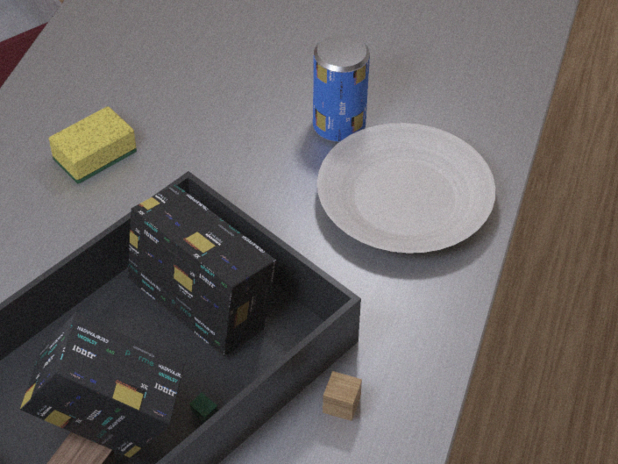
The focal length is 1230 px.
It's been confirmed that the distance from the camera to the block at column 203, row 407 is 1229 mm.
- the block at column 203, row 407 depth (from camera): 1229 mm
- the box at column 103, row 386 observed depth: 1098 mm
